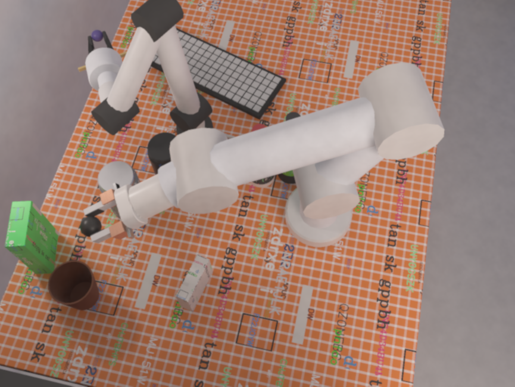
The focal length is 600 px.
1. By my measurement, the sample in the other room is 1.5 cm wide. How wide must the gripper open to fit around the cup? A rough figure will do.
10 cm.
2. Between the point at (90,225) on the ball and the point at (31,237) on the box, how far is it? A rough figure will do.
13 cm.
